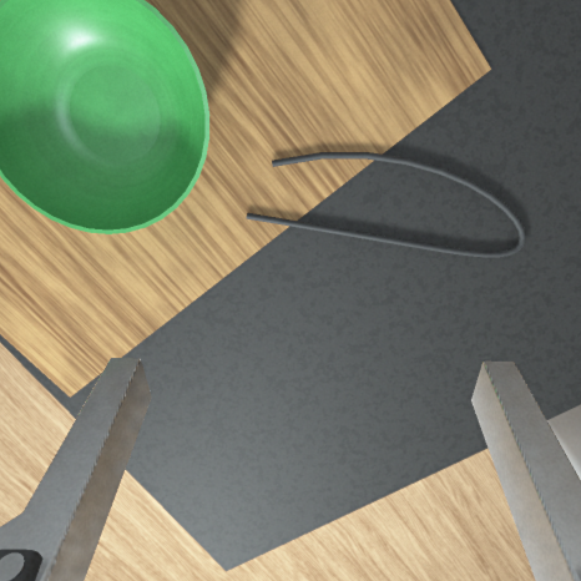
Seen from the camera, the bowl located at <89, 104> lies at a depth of 34.2 cm.
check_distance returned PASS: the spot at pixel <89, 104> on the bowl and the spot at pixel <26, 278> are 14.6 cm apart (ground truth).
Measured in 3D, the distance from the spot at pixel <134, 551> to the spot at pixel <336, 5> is 141.3 cm.
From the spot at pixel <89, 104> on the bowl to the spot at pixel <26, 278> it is 14.6 cm.
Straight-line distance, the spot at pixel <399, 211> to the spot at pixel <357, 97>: 8.3 cm.
